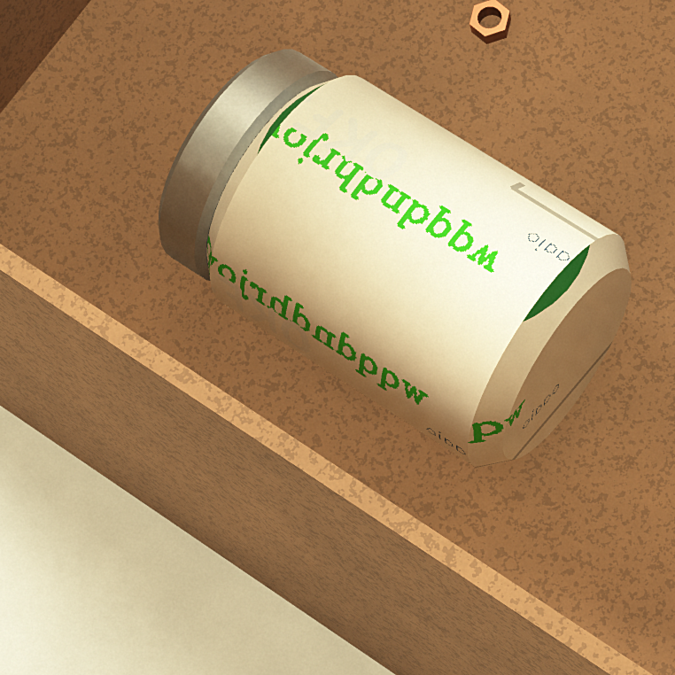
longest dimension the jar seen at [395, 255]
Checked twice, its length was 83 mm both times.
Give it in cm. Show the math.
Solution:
Physical size = 8.3 cm (given)
So the length is 8.3 cm.
